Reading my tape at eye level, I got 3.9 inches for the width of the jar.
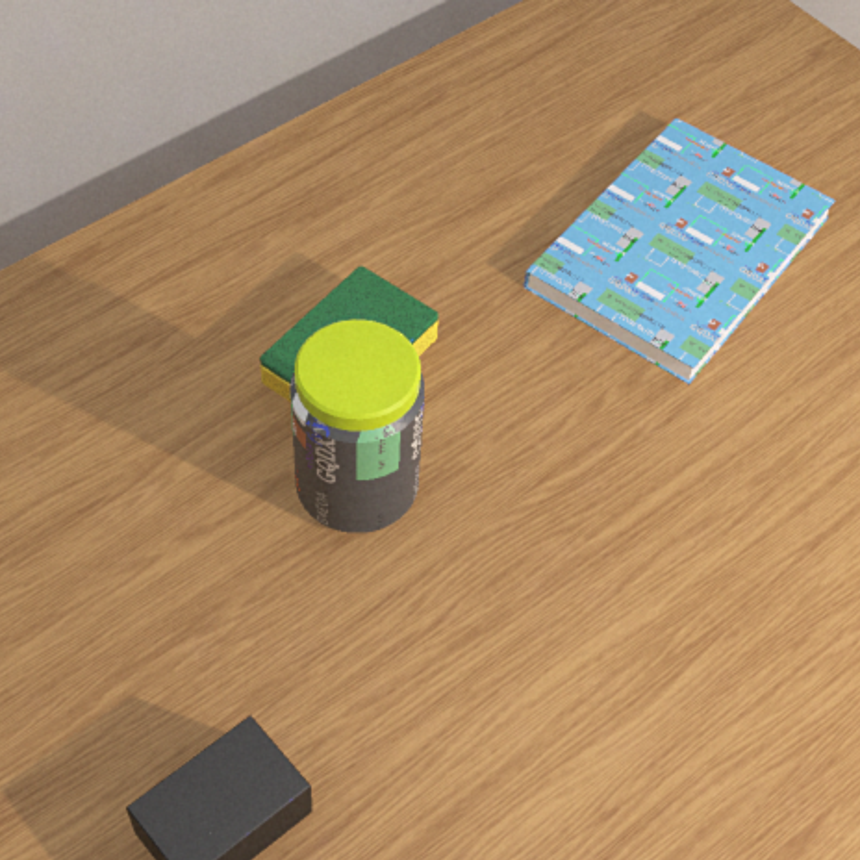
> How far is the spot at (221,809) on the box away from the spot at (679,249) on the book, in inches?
27.3 inches
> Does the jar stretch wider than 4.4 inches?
No
